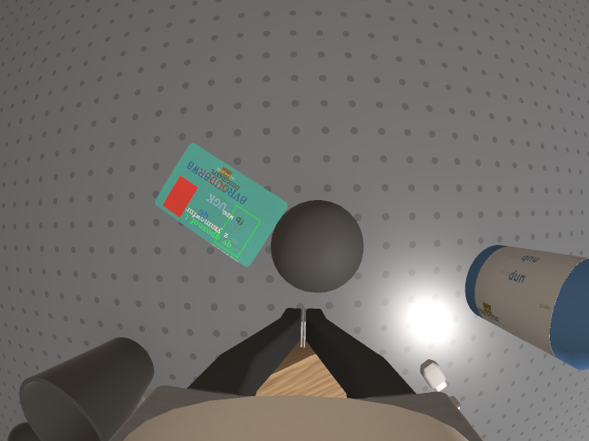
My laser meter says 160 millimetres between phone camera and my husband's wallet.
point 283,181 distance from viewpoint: 214 millimetres
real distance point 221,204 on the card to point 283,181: 47 millimetres
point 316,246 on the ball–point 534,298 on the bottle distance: 134 millimetres
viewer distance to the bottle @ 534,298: 136 millimetres
